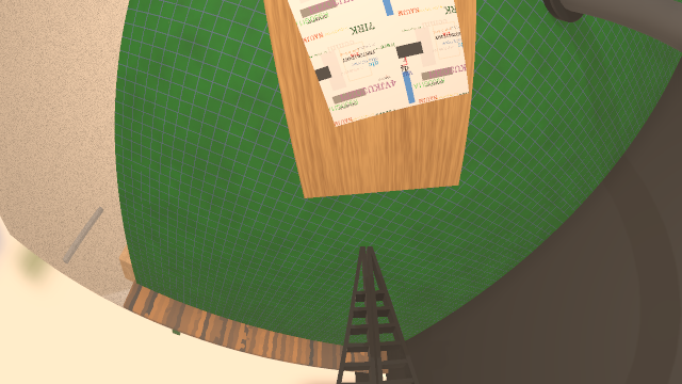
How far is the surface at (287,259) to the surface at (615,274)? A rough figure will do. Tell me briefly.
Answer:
Looks like 76 centimetres.
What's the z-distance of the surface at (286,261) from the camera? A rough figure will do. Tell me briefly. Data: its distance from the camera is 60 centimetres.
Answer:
That's 60 centimetres.
